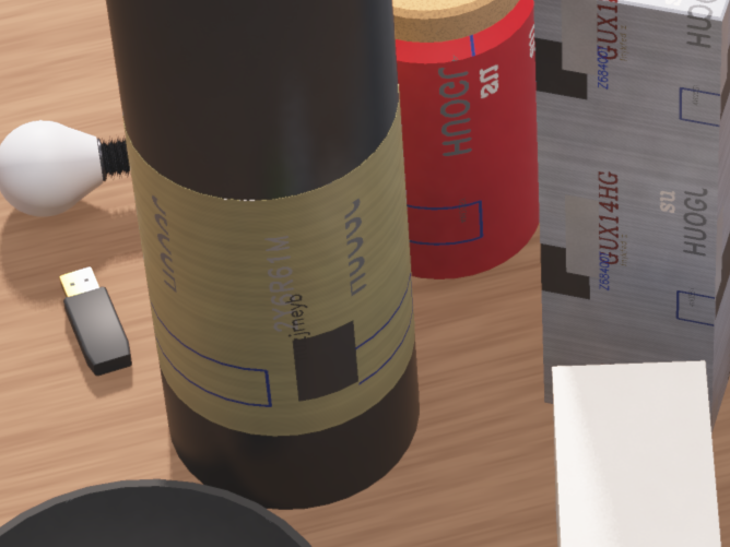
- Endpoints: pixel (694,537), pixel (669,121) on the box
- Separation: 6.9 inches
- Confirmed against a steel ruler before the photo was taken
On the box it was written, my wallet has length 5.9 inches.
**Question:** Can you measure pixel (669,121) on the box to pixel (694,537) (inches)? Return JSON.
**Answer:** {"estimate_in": 6.9}

